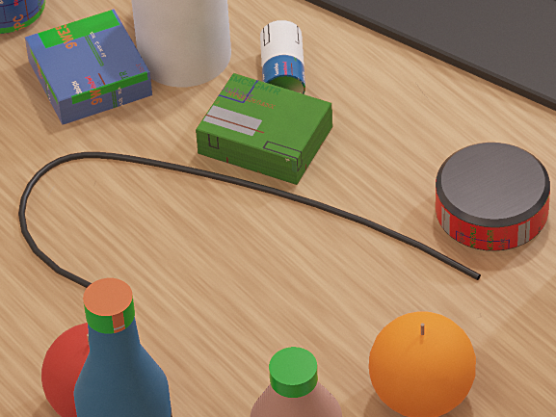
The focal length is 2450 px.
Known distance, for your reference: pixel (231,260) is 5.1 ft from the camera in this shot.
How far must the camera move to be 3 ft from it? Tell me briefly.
Going by the figure you gave, it's 2.1 ft.
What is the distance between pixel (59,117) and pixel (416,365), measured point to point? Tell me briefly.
The distance from pixel (59,117) to pixel (416,365) is 1.1 ft.
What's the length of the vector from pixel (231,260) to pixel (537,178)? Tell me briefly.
Straight-line distance, pixel (231,260) to pixel (537,178): 0.7 ft.
